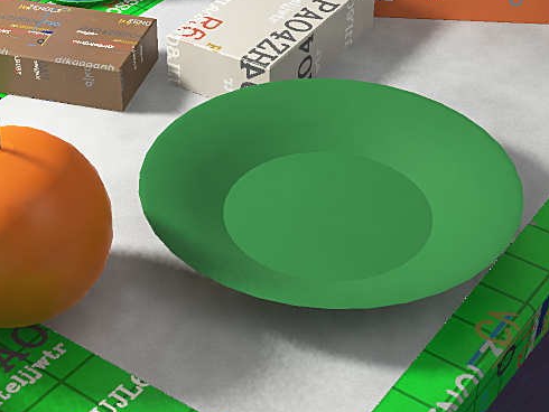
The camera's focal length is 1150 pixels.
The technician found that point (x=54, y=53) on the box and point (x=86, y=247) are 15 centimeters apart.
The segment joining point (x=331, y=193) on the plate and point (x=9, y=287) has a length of 14 centimeters.
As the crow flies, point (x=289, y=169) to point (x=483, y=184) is 7 centimeters.
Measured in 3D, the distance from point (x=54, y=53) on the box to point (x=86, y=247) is 15 centimeters.
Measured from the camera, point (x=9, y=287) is 34 centimeters away.
